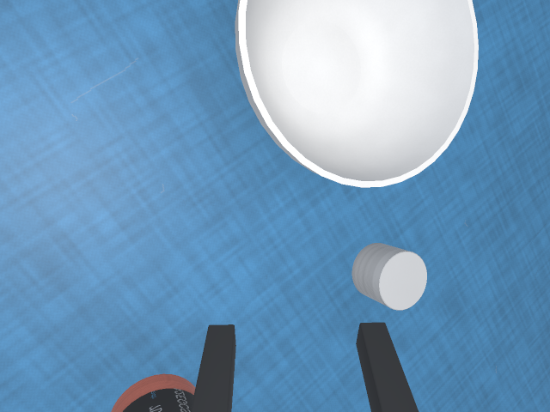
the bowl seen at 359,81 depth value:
0.237 m
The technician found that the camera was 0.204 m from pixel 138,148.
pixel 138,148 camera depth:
0.204 m
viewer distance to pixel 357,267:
0.257 m
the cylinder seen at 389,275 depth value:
0.239 m
